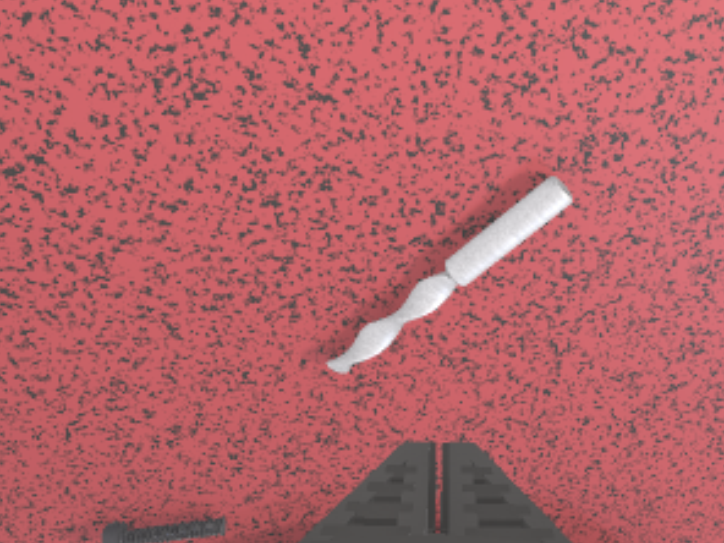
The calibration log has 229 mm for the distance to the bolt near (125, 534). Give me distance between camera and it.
229 mm
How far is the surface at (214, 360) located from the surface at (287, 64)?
~83 mm
